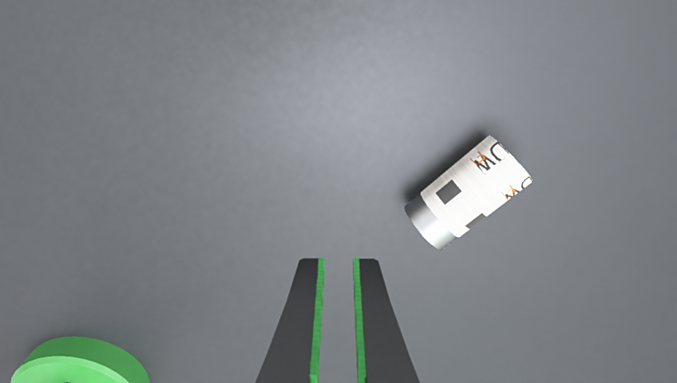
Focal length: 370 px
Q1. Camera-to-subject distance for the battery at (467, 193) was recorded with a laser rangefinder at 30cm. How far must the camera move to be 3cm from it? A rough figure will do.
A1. 27cm

